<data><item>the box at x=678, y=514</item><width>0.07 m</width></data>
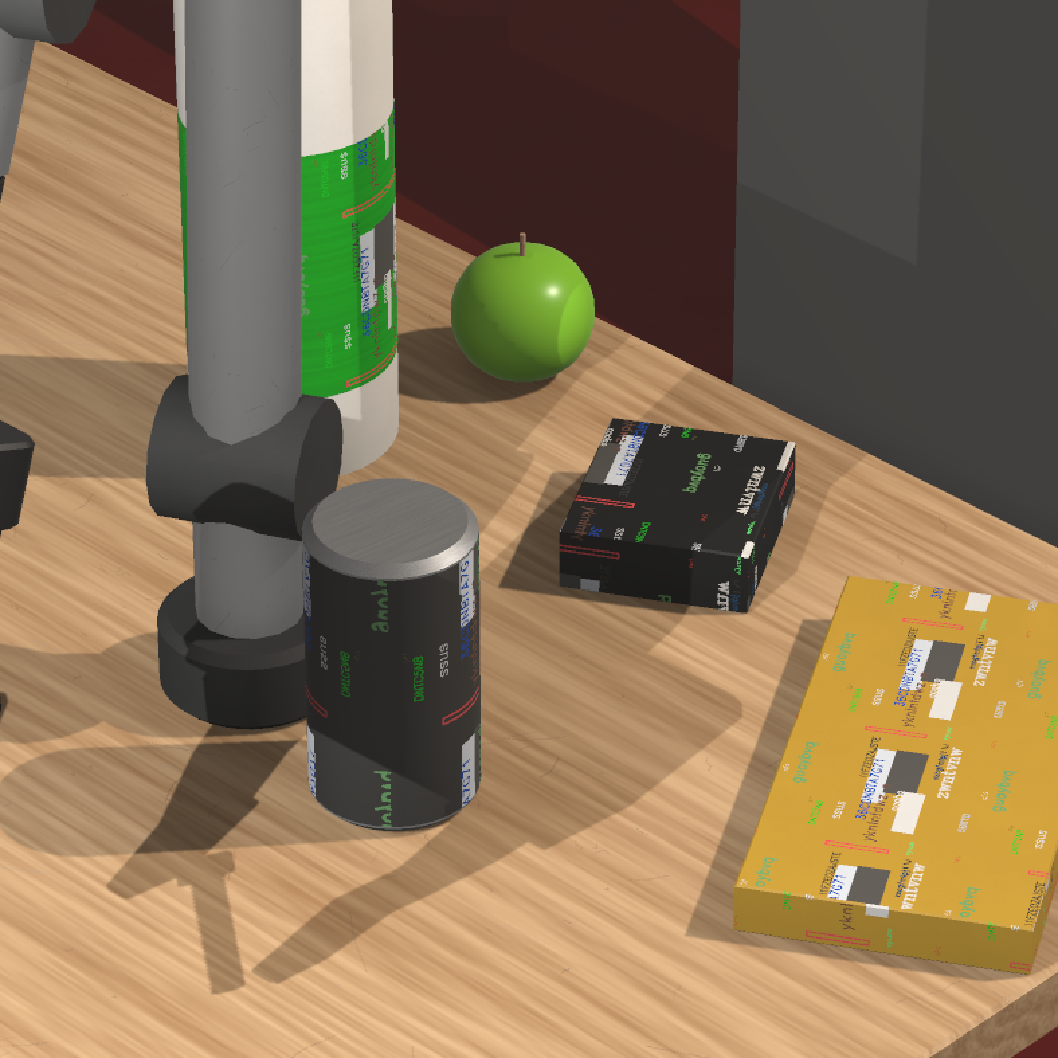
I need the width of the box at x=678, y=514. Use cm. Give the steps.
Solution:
Actual size ≈ 7.0 cm (given)
So the width is 7.0 cm.
